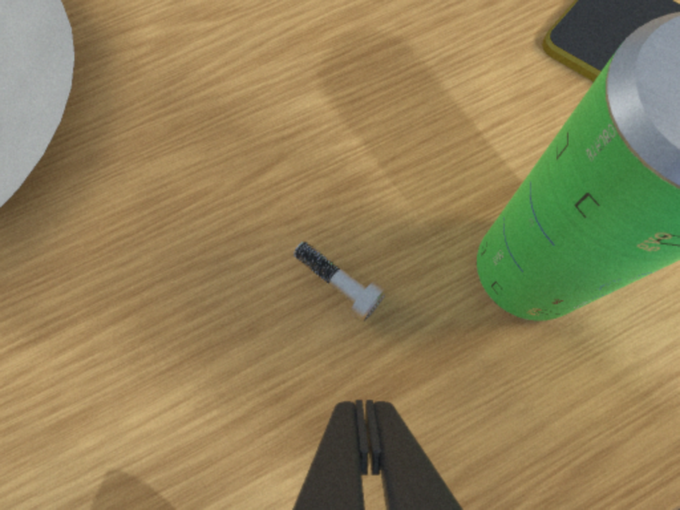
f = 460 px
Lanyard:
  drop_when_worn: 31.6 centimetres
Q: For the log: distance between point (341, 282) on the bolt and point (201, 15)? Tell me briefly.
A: As the crow flies, point (341, 282) on the bolt to point (201, 15) is 19.8 centimetres.
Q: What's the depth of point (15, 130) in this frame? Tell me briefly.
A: The z-distance from the camera to point (15, 130) is 25.2 centimetres.
